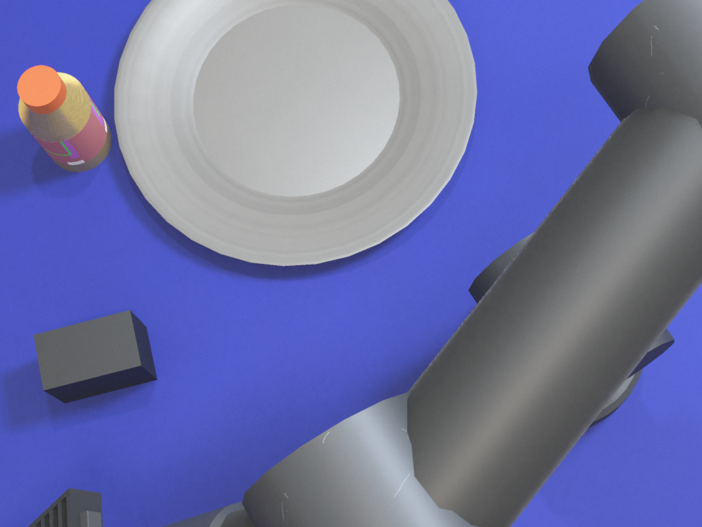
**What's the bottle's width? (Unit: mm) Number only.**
47

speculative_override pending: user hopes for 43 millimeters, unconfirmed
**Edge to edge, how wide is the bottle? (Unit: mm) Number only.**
47

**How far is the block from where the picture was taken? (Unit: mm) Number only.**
836

